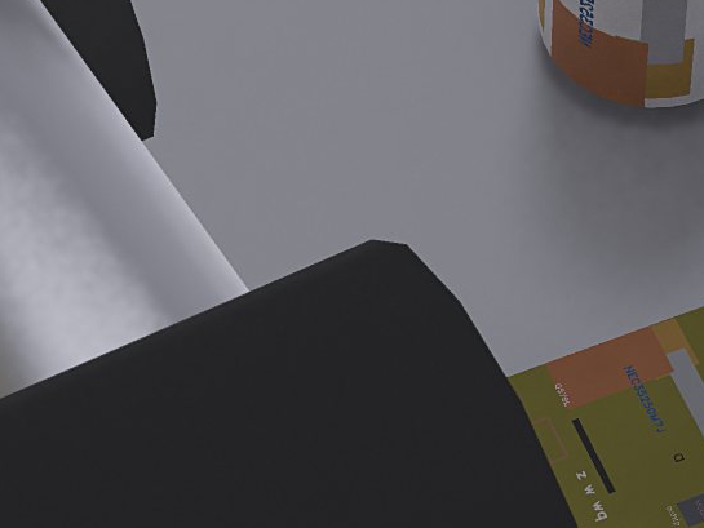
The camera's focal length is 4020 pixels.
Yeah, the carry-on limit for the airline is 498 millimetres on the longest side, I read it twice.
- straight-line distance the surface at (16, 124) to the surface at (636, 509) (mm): 500
